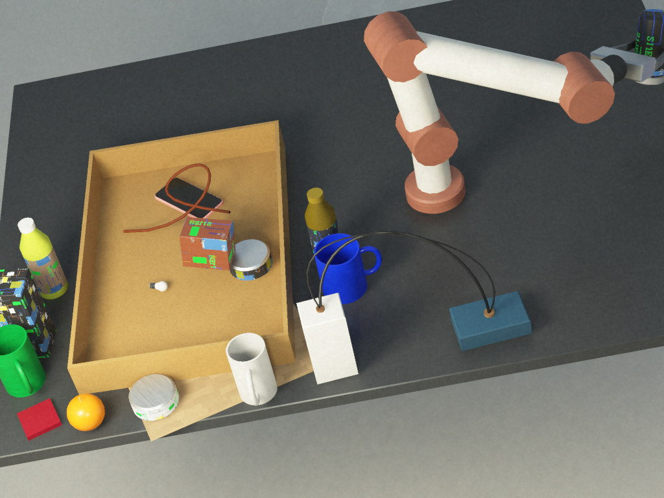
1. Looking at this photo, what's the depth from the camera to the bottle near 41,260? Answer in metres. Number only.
2.71
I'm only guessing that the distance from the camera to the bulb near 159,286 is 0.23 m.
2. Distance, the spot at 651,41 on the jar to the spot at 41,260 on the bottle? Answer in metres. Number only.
1.24
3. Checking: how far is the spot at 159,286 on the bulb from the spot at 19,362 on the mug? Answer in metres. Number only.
0.32
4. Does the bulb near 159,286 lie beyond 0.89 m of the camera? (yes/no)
yes
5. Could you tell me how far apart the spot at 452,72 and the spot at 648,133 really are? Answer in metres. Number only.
0.53
